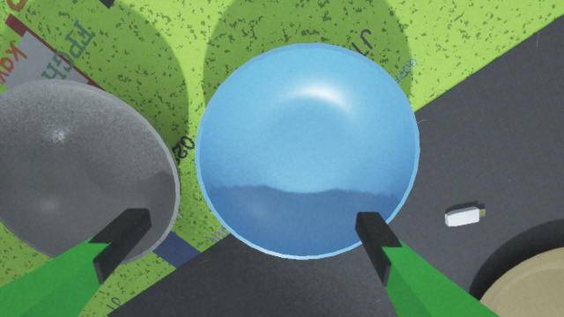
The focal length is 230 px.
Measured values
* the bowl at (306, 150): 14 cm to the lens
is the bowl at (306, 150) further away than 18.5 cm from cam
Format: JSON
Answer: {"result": false}
